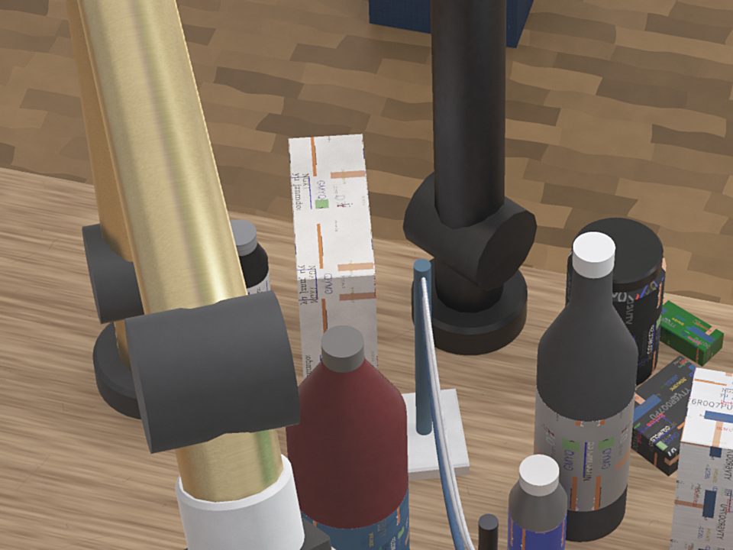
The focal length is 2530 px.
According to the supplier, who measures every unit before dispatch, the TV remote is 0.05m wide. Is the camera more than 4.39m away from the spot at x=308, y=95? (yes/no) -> no
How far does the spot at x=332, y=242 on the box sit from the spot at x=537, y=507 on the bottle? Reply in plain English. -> Looks like 0.26m.
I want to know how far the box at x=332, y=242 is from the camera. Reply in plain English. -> I'd estimate 1.99m.
